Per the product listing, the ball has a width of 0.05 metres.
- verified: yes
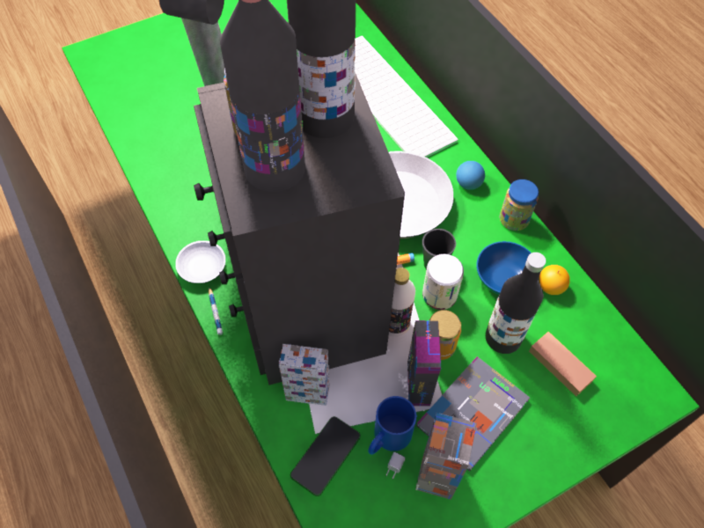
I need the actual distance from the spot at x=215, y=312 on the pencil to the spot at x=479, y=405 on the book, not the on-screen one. roughly 0.447 metres
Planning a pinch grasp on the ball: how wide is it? 0.05 metres
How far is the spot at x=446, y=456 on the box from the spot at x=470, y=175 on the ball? roughly 0.567 metres
